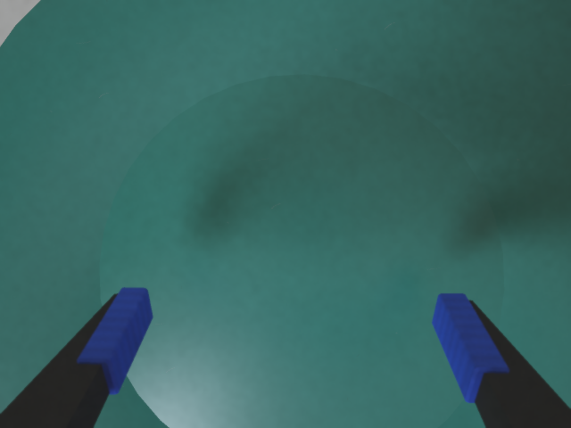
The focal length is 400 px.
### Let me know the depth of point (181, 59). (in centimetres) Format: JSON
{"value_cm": 12.4}

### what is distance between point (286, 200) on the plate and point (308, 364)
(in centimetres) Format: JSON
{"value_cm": 5.2}

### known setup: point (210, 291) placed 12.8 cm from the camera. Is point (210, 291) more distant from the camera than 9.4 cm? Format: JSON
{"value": true}

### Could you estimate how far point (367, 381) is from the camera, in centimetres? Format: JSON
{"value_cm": 12.5}

